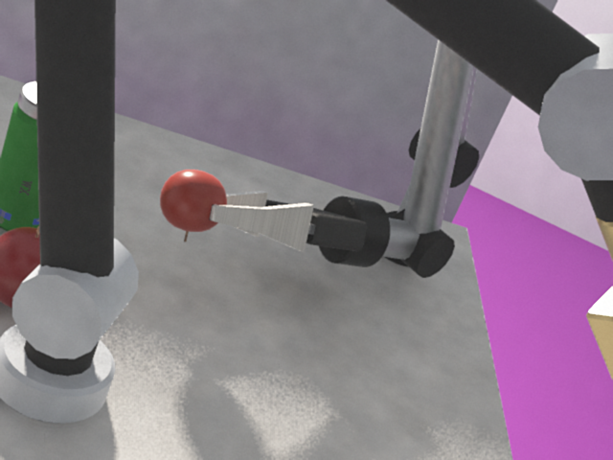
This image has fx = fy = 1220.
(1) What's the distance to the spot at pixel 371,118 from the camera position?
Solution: roughly 154.1 cm
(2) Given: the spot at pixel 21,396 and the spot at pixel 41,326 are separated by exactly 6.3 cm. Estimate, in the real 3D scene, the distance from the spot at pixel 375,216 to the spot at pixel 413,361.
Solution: roughly 14.9 cm
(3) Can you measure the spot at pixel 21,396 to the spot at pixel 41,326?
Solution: 6.3 cm
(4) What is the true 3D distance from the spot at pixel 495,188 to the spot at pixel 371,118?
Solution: roughly 222.5 cm
